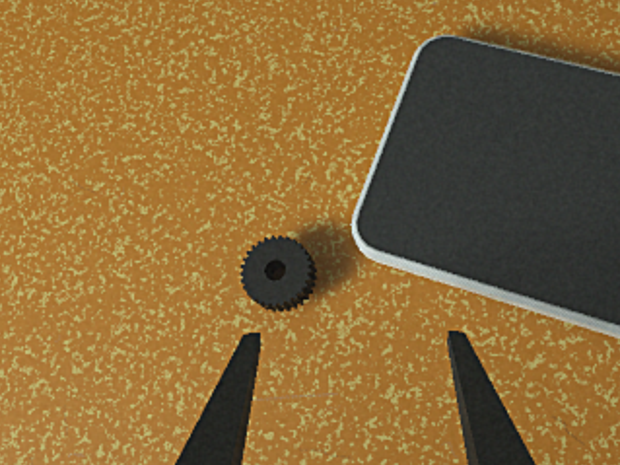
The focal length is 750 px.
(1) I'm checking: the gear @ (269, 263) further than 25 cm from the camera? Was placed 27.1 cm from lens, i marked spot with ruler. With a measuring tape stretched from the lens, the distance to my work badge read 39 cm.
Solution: yep
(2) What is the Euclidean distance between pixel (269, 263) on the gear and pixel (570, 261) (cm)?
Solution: 10.5 cm
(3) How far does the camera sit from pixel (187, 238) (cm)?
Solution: 29.2 cm
